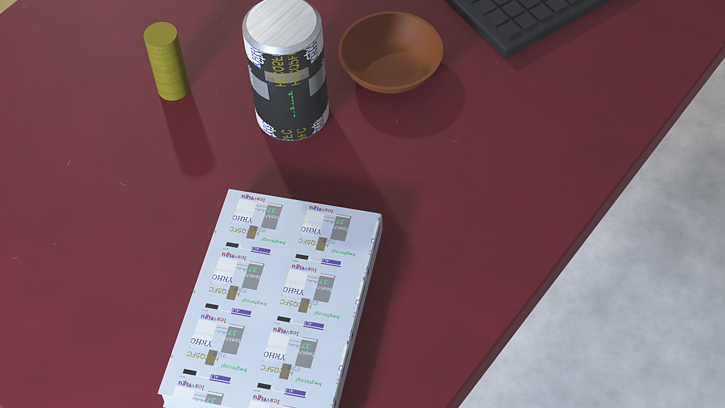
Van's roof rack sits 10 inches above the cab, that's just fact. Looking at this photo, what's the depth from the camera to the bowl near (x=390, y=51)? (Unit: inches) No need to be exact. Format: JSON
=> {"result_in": 43}
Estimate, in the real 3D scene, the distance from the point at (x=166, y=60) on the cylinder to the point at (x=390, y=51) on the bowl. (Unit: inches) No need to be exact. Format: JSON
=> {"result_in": 8}
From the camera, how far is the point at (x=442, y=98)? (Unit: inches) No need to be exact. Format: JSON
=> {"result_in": 42}
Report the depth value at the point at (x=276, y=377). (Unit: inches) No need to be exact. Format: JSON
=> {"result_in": 35}
